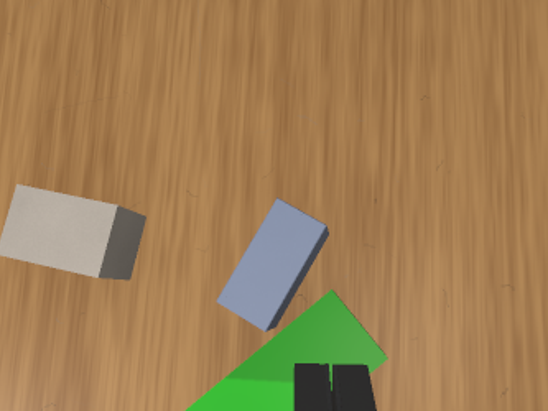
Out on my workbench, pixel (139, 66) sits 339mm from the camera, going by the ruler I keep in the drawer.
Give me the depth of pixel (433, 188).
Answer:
300mm
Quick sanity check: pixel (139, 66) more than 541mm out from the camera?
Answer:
No
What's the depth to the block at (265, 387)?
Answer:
271mm
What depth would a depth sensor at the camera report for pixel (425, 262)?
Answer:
294mm
